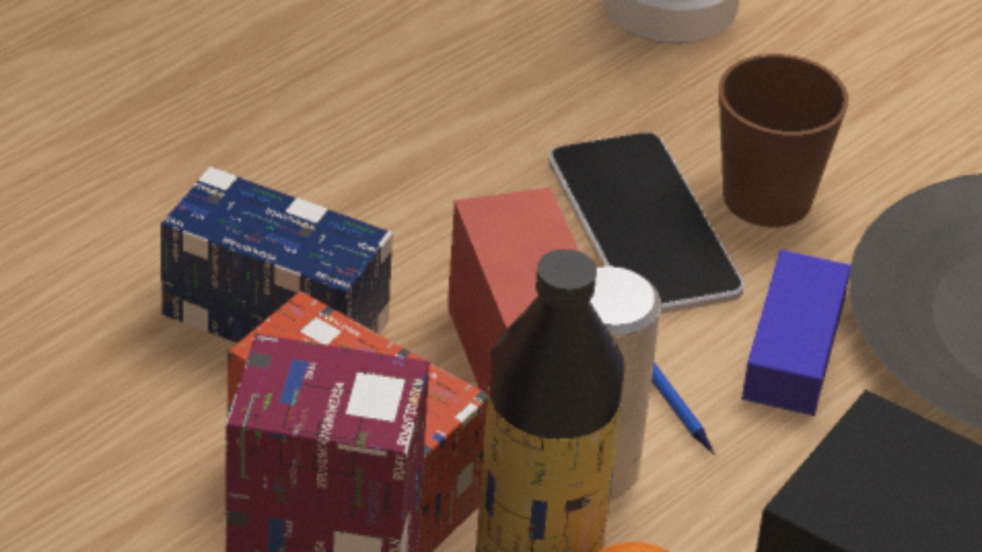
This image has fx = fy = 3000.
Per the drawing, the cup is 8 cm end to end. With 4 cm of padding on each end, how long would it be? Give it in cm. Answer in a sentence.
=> Going by the figure you gave, it's 16 cm.
